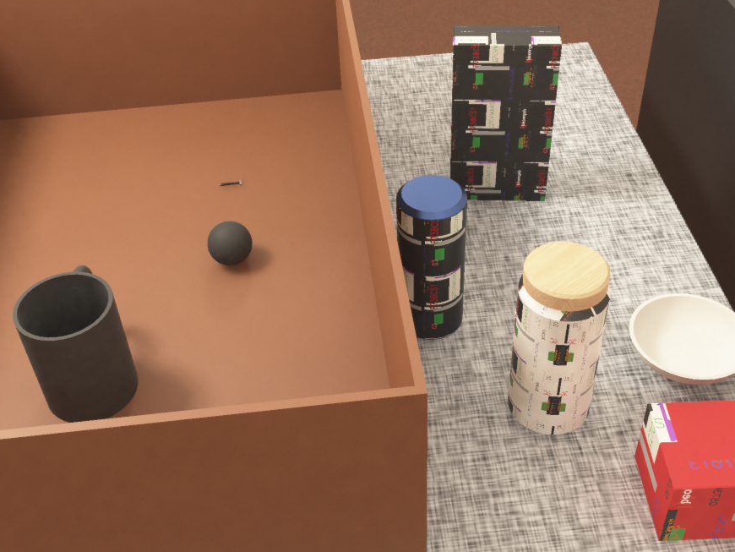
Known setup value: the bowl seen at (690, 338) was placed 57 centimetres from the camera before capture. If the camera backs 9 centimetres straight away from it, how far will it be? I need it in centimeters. 66 centimetres
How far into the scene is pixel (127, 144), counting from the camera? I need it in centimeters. 75 centimetres
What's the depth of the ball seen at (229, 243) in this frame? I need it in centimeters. 62 centimetres
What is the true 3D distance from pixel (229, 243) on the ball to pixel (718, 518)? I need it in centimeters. 34 centimetres
